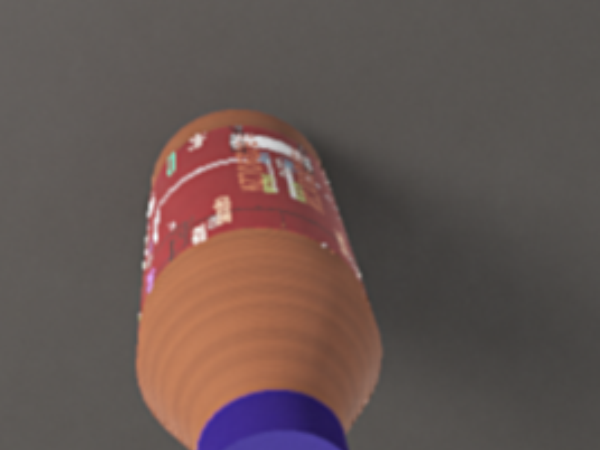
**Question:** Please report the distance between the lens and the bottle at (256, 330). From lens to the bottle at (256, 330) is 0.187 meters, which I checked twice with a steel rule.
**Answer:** 0.187 meters

